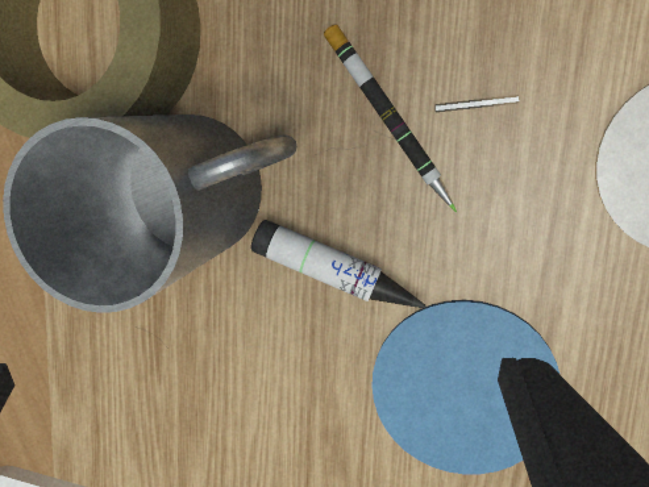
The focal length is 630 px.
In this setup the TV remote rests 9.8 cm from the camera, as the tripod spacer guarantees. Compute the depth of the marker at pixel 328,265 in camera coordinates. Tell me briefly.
Approximately 32.4 cm.
